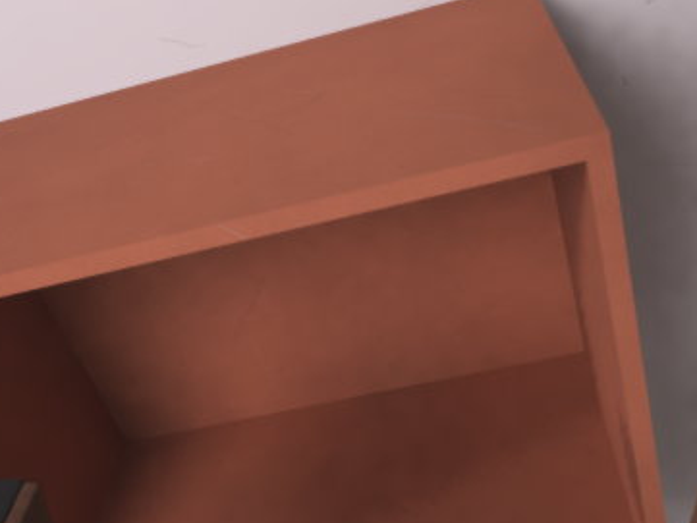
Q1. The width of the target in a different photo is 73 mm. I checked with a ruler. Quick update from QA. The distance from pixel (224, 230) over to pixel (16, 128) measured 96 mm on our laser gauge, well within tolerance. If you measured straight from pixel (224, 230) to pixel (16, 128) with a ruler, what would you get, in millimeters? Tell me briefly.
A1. The distance from pixel (224, 230) to pixel (16, 128) is 96 mm.

